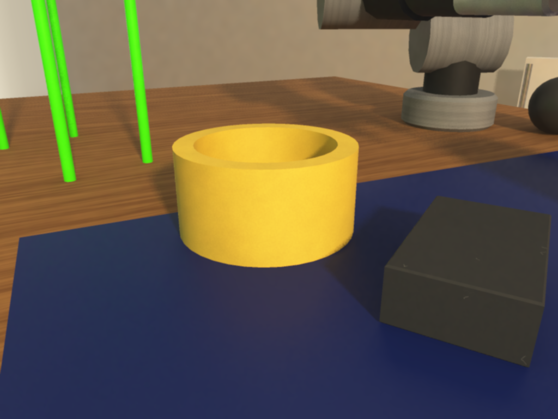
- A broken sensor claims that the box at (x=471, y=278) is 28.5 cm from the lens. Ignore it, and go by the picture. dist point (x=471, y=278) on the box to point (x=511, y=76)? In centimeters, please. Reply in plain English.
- It's about 278.2 cm.
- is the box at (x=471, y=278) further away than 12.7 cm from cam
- Yes
